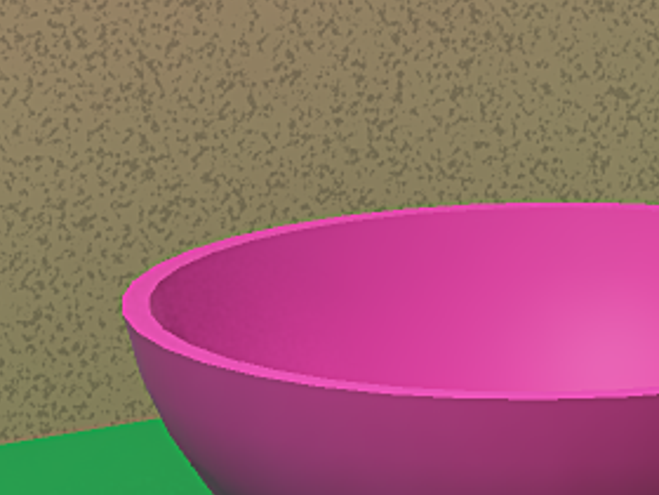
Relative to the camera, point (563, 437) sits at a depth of 51.1cm.
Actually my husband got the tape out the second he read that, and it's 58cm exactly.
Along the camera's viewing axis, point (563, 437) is 58cm out.
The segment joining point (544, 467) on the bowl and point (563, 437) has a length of 0.5cm.
